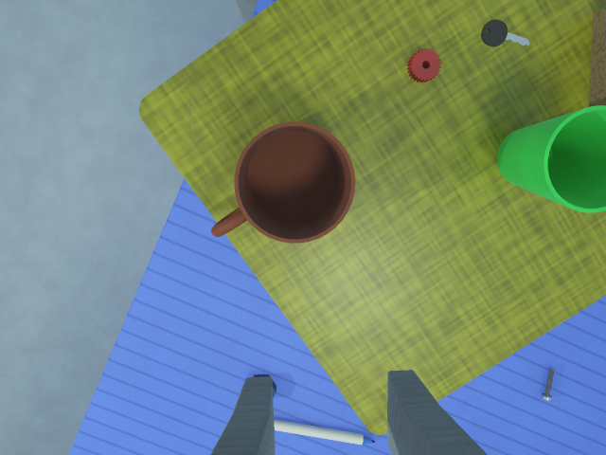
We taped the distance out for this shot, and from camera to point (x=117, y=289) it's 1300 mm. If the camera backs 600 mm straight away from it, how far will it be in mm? 1900
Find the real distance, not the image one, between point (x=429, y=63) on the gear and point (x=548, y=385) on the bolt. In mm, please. 351
